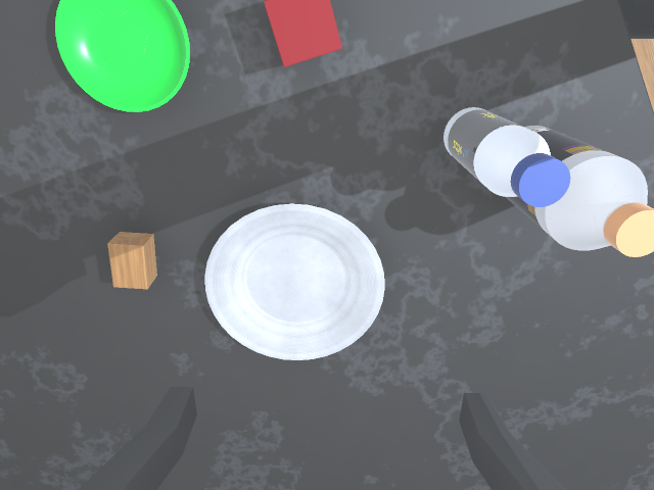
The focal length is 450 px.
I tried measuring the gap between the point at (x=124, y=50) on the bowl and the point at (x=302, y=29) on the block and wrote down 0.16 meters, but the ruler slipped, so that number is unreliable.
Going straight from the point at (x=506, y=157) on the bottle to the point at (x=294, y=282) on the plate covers 0.24 meters.
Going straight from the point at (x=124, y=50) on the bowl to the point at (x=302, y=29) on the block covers 0.15 meters.
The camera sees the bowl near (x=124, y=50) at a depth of 0.36 meters.
